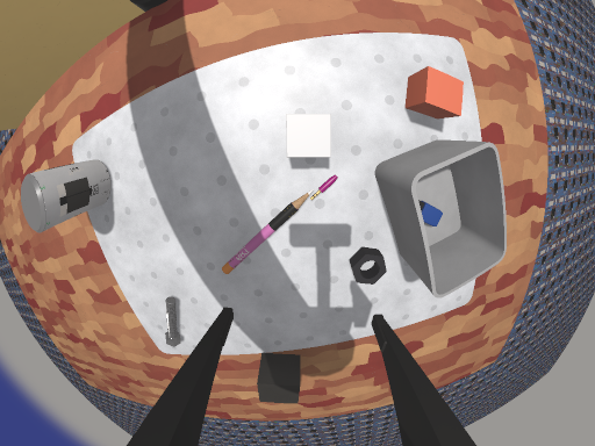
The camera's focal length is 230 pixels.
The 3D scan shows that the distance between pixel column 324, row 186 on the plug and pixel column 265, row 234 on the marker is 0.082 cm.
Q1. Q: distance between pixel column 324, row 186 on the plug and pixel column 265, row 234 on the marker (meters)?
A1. 0.082 cm can't be right. It looks like about 0.082 metres.

